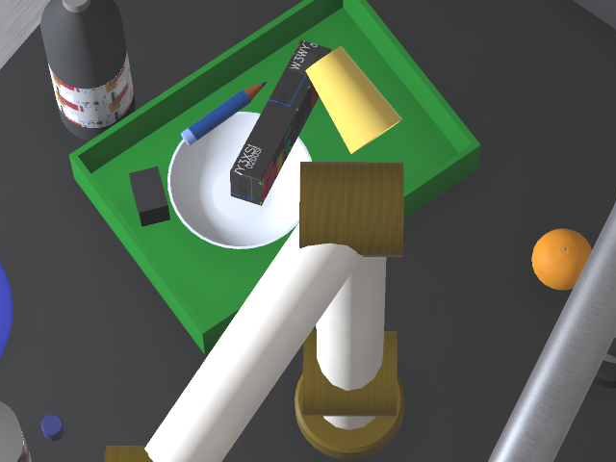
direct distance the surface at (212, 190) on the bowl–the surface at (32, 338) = 0.3 m
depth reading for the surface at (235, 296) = 3.4 m
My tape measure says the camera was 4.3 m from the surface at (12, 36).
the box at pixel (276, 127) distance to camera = 3.4 m
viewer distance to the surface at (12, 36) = 4.3 m
